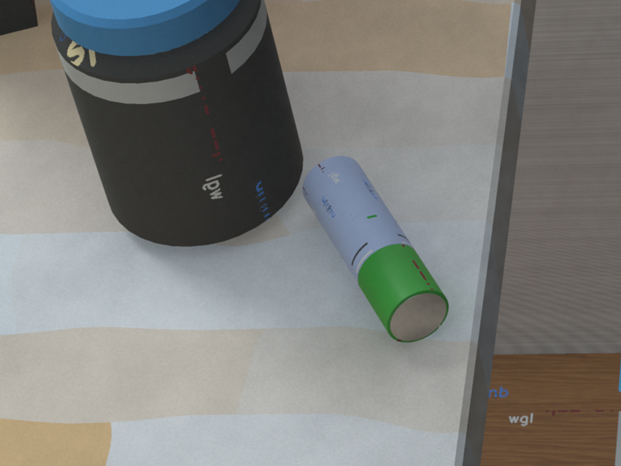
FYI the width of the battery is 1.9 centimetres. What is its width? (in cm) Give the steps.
Physical size = 1.9 cm (your figure)
There's nothing to calculate: the width is 1.9 cm.
